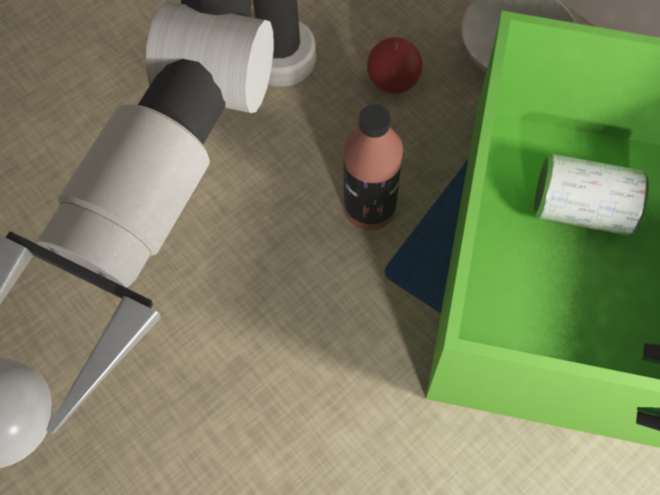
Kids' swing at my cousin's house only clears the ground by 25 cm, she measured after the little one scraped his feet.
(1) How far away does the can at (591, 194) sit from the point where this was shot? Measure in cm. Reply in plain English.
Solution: I'd say 83.6 cm.
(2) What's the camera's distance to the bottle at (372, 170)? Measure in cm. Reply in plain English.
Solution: That's 78.7 cm.
